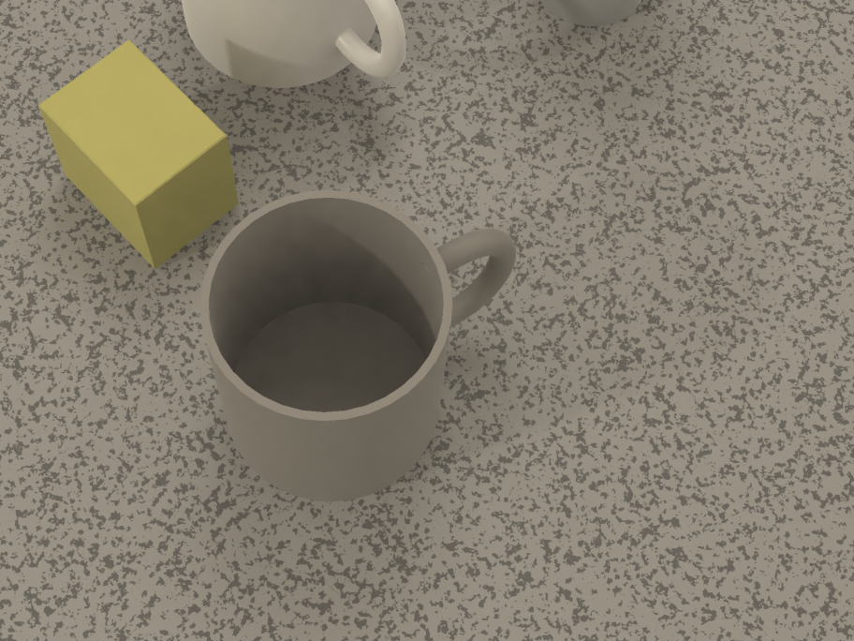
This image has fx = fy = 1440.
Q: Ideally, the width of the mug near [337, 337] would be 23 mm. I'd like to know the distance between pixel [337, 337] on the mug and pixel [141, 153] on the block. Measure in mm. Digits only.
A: 107
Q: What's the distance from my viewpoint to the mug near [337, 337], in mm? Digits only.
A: 581
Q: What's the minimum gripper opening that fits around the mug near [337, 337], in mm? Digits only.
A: 92
